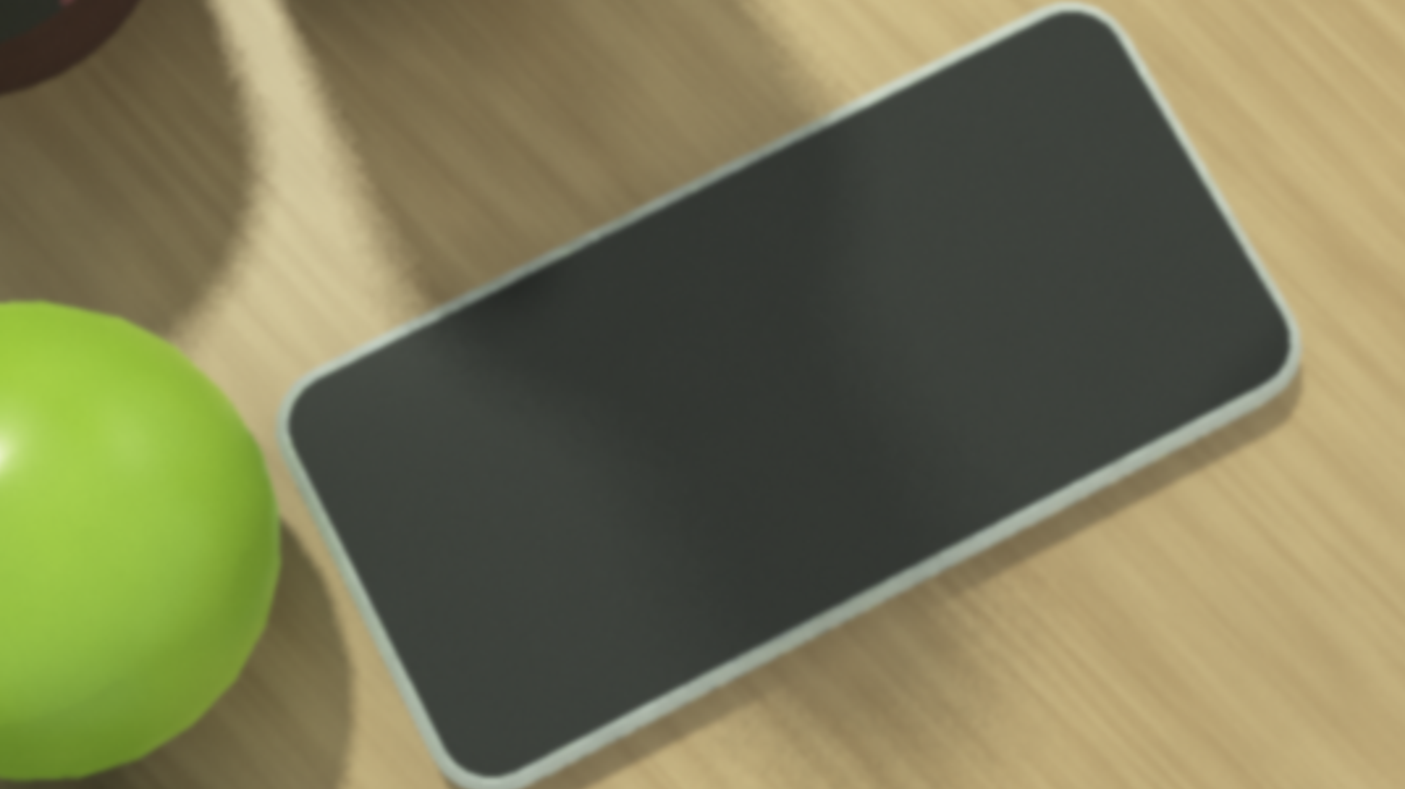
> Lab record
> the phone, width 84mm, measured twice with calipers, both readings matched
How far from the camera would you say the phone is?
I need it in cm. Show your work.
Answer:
Real size ≈ 8.4 cm, as given
Edges: (687, 185), (892, 595)
Apparent size = √((892 − 687)² + (595 − 185)²) = 458 px
Focal length ≈ 1770 px
Depth = focal length × real size ÷ apparent size = 1770 × 8.4 ÷ 458 = 32.5 cm
